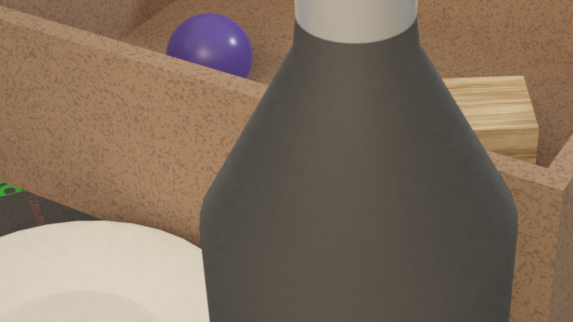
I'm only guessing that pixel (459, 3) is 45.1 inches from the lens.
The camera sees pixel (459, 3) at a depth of 33.6 inches.
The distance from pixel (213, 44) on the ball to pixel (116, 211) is 5.3 inches.
